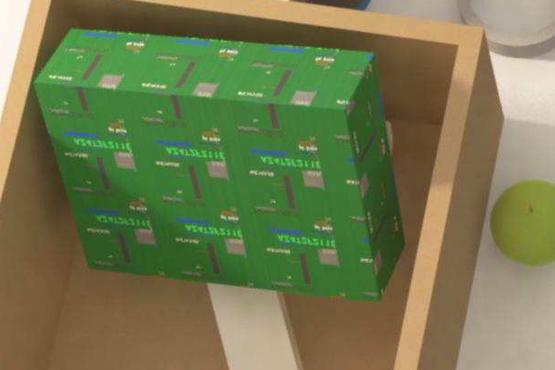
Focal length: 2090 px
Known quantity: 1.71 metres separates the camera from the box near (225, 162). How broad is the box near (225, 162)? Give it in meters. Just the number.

0.29

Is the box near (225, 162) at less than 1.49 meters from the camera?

No.

